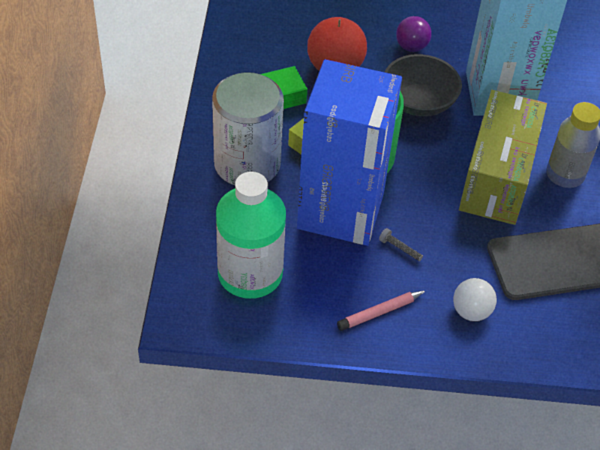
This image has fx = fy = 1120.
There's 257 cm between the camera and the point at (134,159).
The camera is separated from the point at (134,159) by 257 cm.
